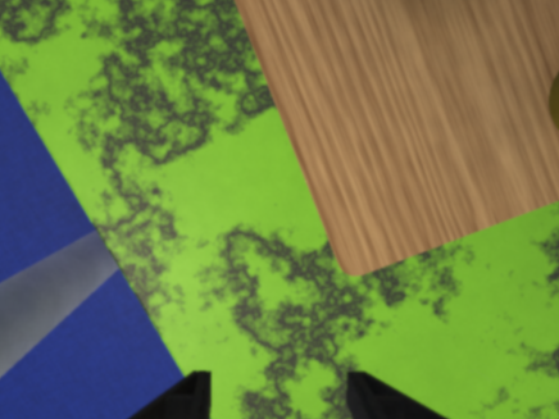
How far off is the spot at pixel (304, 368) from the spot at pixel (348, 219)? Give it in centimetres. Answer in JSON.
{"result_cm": 8.3}

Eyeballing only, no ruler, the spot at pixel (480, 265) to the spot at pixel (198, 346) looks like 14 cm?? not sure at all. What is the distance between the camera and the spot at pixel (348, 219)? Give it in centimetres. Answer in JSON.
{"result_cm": 26.2}

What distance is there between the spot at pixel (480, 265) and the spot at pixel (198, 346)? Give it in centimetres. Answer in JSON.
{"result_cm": 15.4}

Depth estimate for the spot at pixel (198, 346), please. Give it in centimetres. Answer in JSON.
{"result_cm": 26.9}

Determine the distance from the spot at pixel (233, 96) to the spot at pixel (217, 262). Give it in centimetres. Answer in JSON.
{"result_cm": 8.7}

